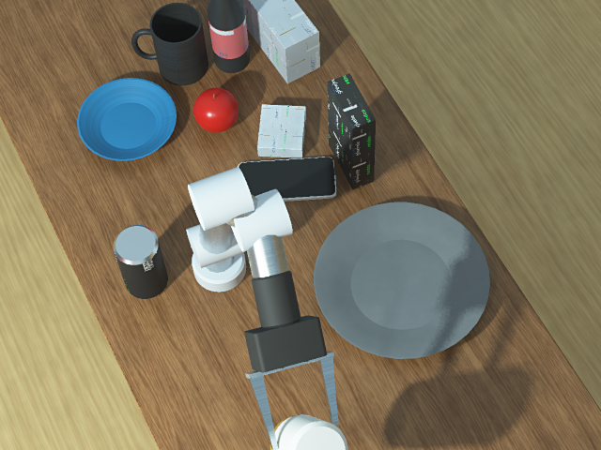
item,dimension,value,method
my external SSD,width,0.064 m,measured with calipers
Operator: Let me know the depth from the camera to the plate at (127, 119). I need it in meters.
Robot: 2.15 m
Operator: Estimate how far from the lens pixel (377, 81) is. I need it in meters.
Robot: 2.18 m
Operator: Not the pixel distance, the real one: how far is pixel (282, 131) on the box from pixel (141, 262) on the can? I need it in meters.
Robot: 0.36 m
